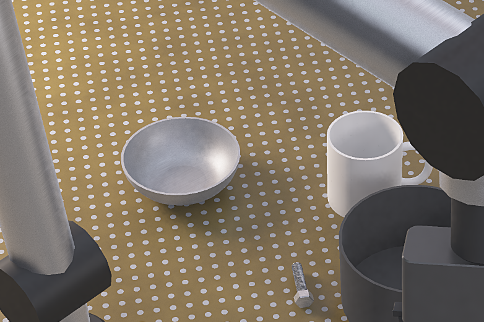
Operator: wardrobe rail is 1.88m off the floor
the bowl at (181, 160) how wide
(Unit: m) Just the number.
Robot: 0.14
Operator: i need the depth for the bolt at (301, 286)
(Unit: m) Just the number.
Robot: 1.74
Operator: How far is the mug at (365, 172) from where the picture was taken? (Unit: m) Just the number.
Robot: 1.79
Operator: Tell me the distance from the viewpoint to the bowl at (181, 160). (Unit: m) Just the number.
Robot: 1.91
